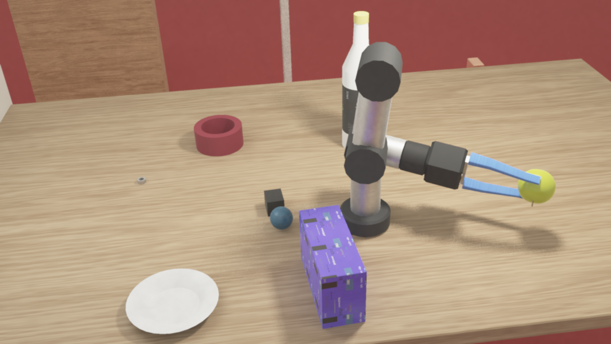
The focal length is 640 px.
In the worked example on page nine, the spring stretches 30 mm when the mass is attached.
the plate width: 145 mm
